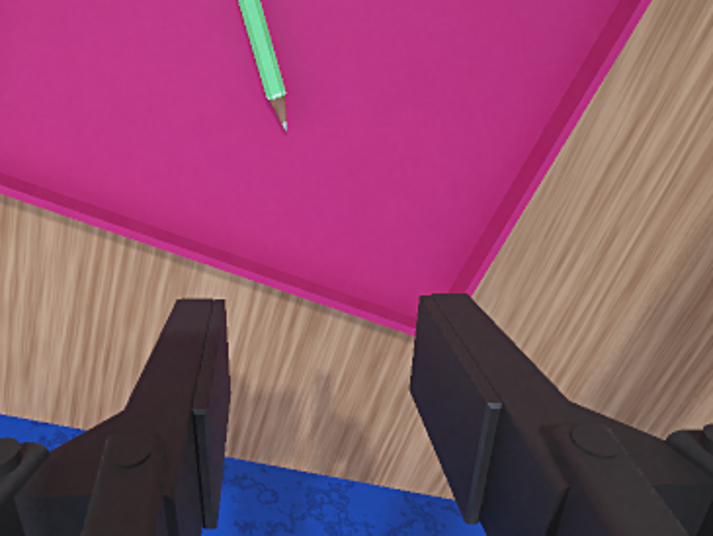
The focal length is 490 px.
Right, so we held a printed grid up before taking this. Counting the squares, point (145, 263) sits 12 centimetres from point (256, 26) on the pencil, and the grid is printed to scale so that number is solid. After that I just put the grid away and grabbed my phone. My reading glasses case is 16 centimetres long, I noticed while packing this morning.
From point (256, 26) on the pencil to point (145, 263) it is 12 centimetres.
